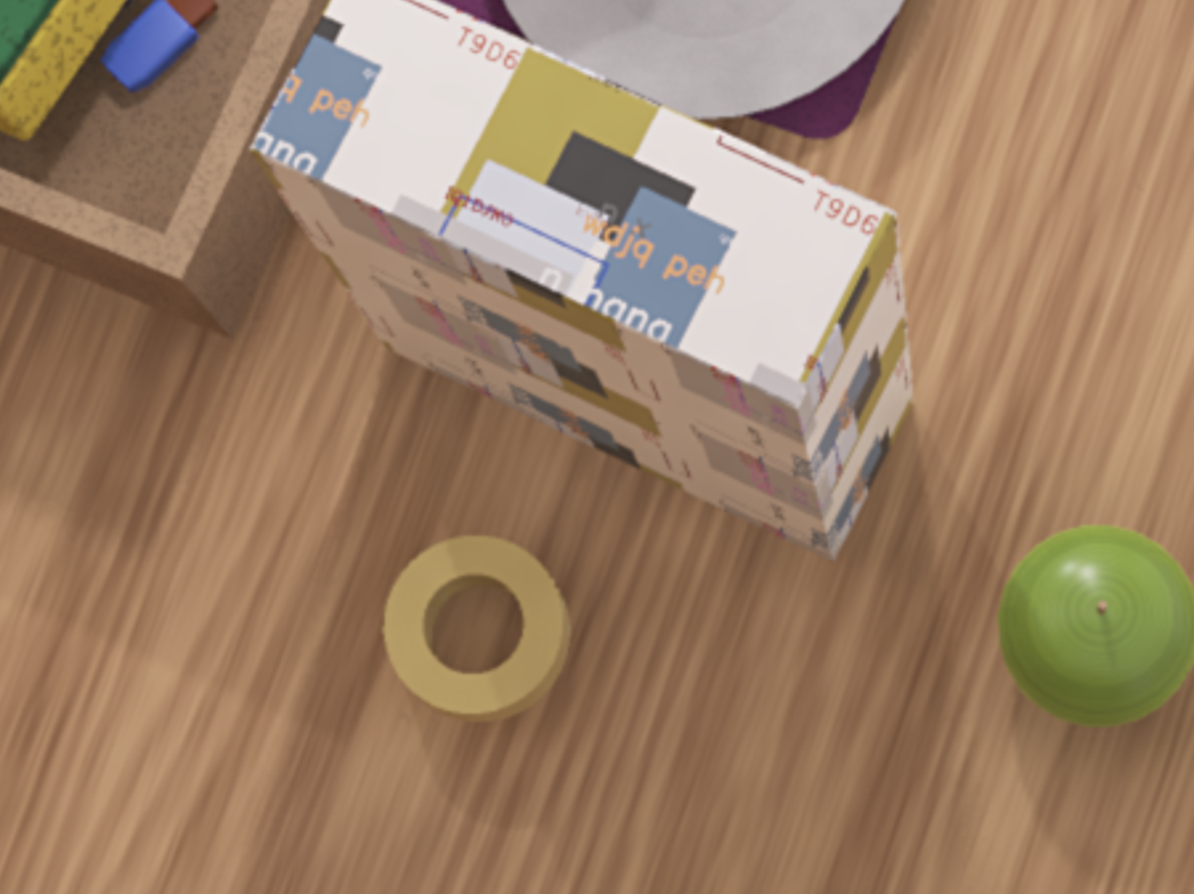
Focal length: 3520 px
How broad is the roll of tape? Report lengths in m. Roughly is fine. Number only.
0.06
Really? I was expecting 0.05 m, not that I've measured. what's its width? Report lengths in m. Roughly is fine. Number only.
0.06
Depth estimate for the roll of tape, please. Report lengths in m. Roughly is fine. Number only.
1.11
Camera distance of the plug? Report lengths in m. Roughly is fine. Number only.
1.16
